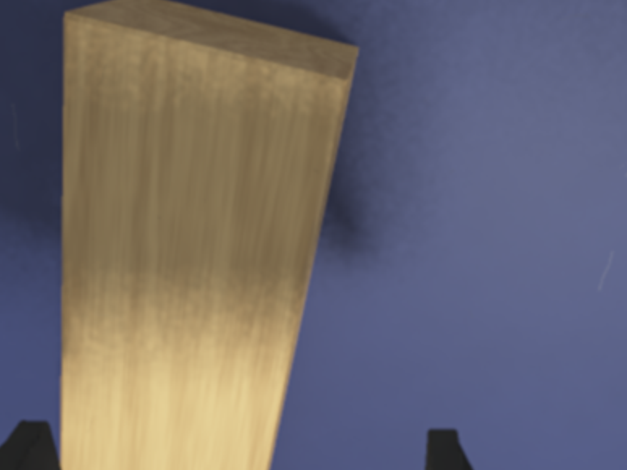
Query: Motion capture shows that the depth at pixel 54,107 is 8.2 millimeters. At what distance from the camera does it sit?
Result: About 169 millimeters, going by the photo. Is 8.2 millimeters a typo?
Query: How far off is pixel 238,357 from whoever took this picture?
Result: 147 millimeters
